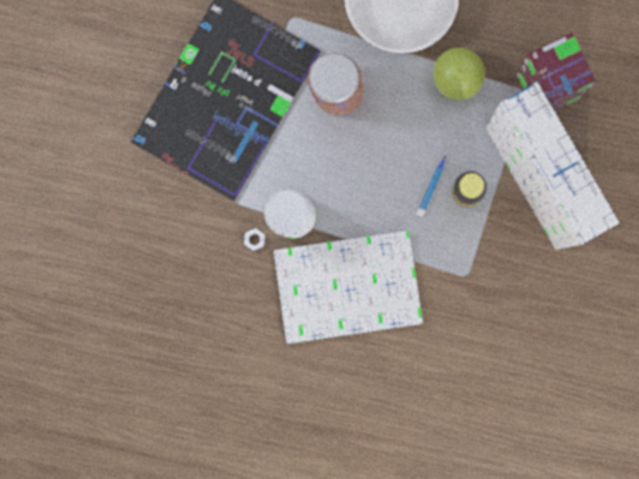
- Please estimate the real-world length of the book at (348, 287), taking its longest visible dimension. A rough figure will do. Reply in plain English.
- Somewhere around 18 cm.
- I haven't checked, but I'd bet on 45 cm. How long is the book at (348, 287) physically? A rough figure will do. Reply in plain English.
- Around 18 cm long.
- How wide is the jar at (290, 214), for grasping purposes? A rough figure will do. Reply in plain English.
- About 6 cm.
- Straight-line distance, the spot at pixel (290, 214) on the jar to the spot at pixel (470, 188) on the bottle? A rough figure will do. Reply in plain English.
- About 24 cm, straight-line.
